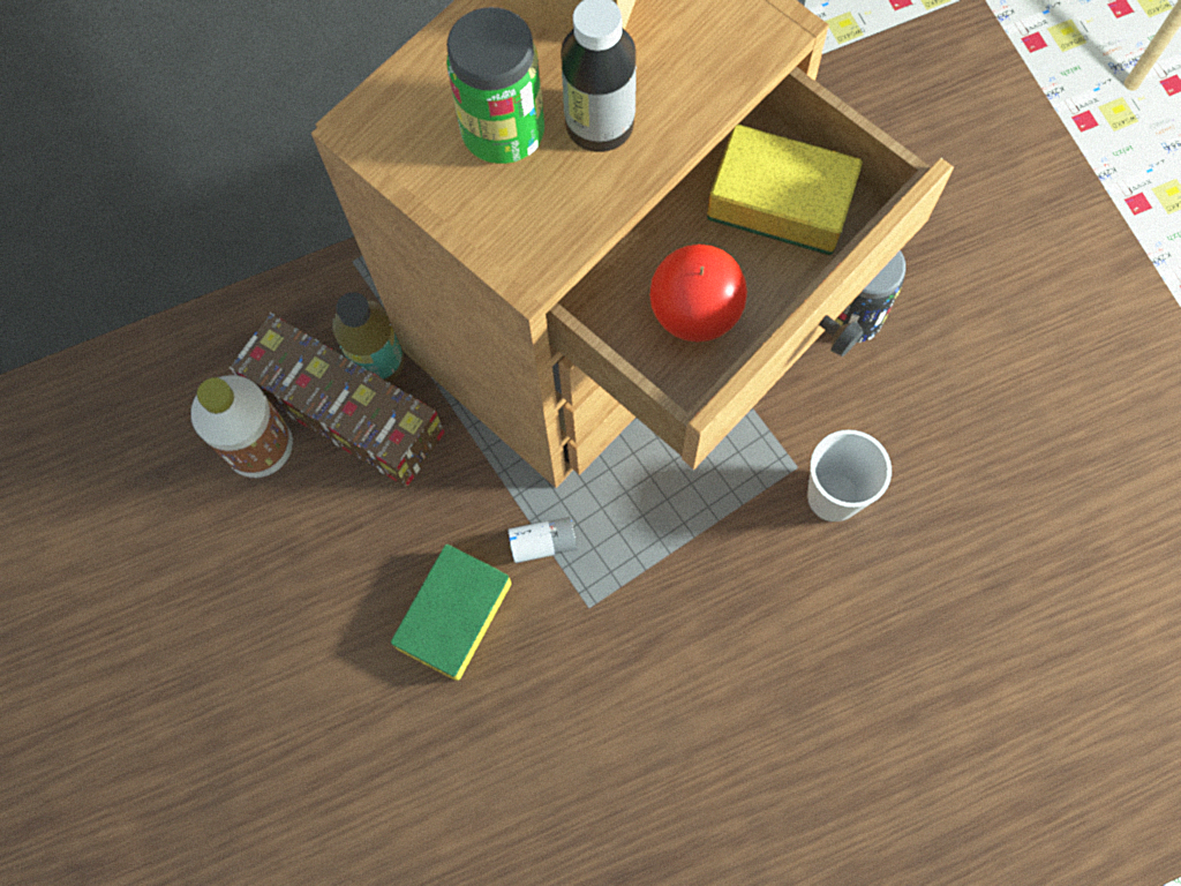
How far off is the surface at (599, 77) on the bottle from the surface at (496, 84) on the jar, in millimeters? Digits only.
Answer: 67
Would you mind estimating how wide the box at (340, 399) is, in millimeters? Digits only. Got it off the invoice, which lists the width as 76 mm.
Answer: 76
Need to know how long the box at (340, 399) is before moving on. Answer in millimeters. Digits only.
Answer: 207
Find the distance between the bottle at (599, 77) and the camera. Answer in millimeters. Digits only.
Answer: 817
